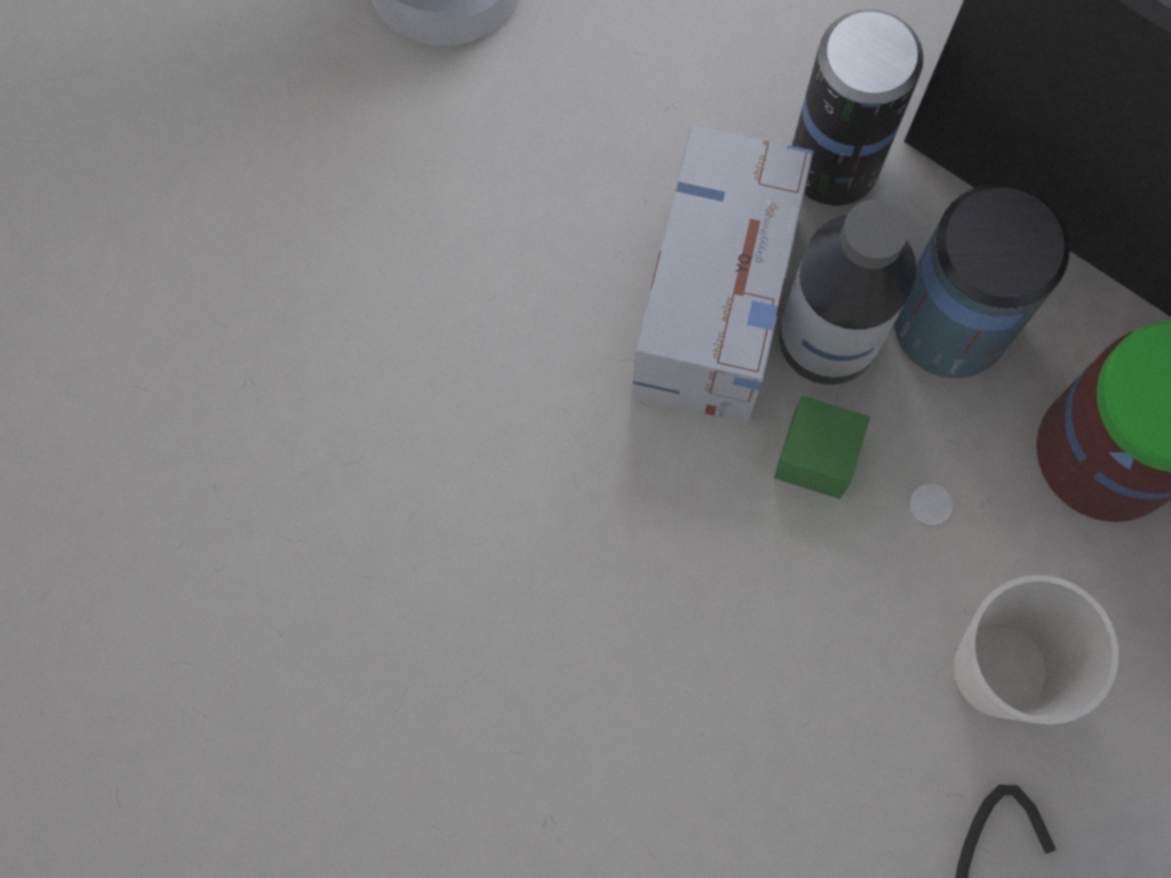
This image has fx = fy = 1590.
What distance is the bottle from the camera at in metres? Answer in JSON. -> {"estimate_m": 0.774}
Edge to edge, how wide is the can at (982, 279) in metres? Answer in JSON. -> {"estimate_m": 0.065}
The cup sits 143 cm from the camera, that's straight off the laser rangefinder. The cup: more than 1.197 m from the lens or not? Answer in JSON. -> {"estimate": true}
